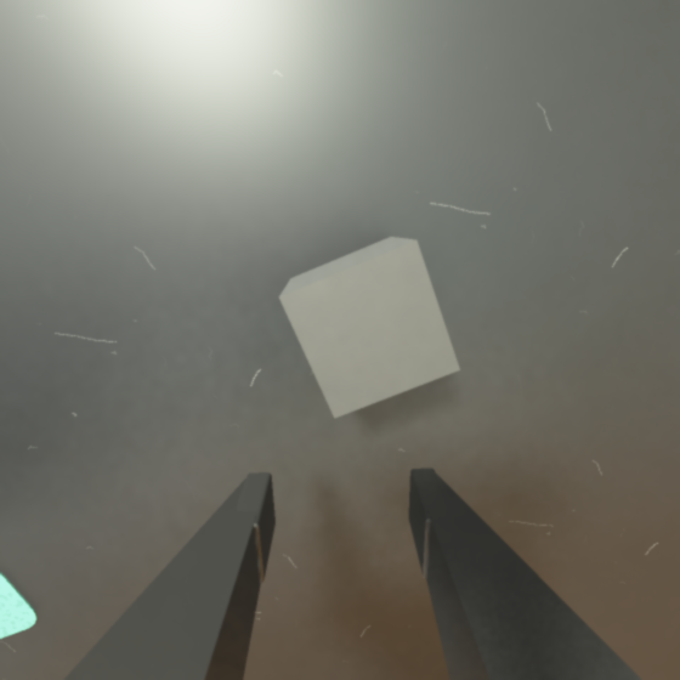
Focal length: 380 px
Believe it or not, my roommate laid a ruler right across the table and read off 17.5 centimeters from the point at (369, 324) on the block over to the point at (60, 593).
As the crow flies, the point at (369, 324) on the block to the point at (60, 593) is 17.5 centimeters.
